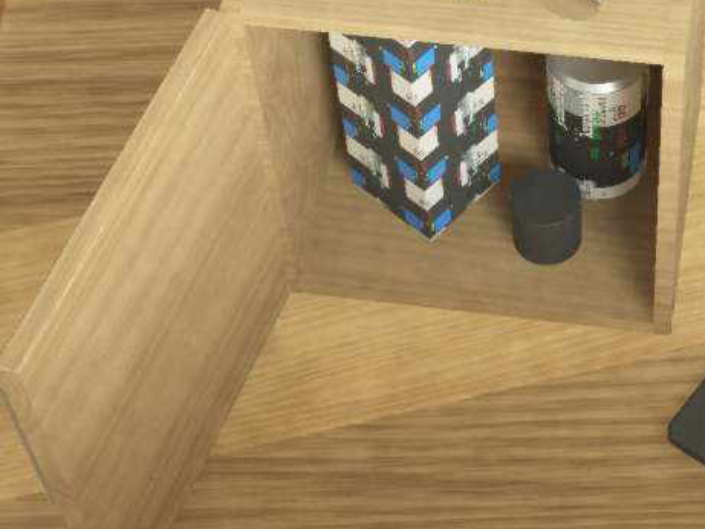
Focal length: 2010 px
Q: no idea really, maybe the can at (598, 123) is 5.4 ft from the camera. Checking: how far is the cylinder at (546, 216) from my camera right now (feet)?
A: about 4.2 ft
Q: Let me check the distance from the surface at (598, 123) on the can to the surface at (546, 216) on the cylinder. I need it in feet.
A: about 0.2 ft
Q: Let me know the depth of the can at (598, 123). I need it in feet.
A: about 4.2 ft
